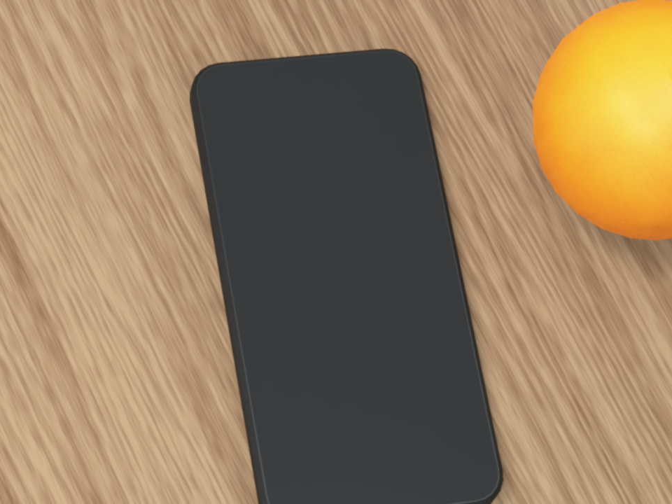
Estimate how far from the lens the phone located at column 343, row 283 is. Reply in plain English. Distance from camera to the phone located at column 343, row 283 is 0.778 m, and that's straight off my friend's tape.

From what you told me, 0.778 m.

